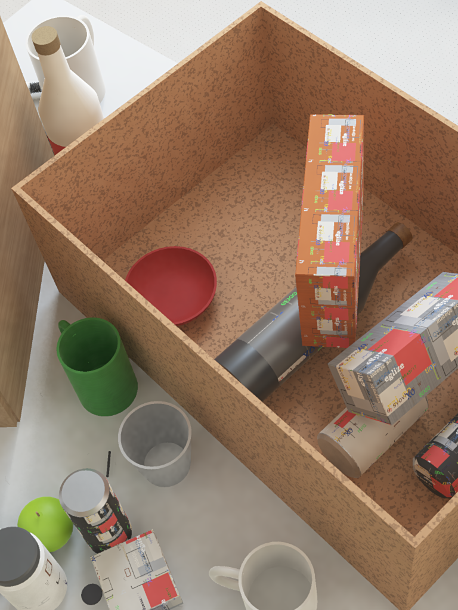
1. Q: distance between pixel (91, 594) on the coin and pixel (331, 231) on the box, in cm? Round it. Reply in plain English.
About 48cm.
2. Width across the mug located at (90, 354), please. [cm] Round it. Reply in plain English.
The mug located at (90, 354): about 7cm.
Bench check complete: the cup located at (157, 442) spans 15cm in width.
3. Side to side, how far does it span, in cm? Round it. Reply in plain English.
It's 15cm, as stated.
